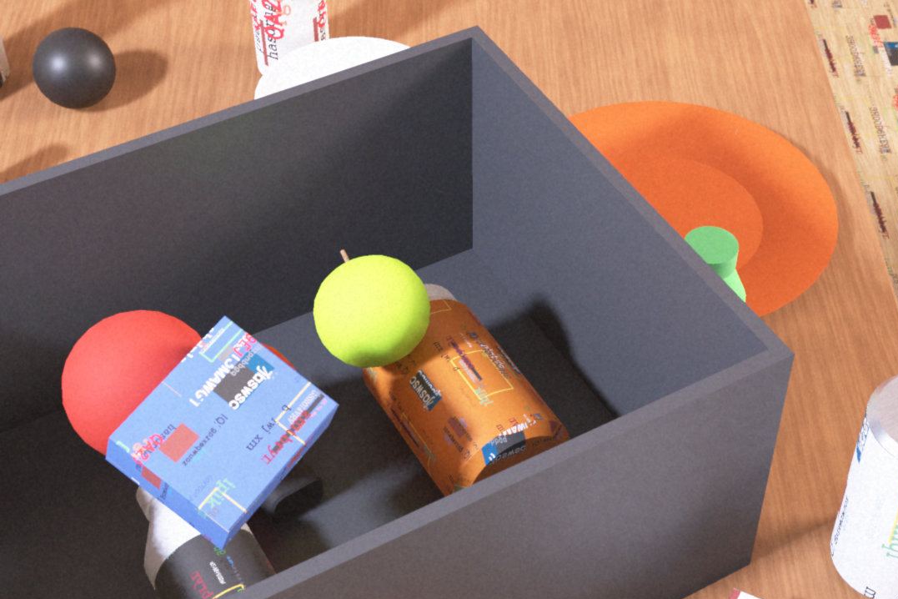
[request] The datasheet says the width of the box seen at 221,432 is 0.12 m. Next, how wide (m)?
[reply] 0.12
